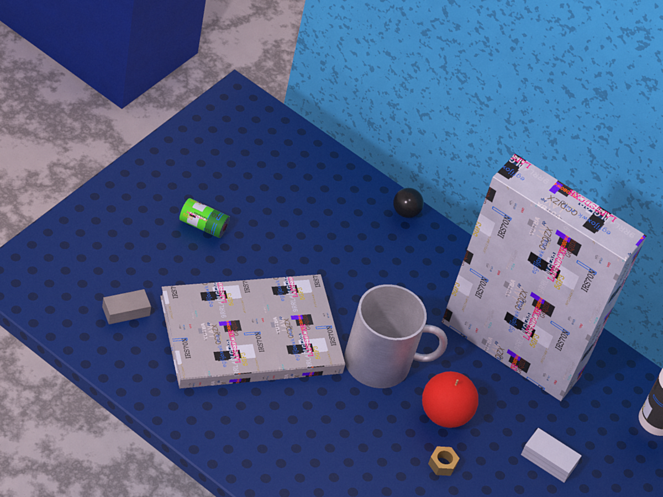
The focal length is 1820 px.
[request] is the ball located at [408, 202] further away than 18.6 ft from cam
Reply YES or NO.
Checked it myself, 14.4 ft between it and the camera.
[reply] NO
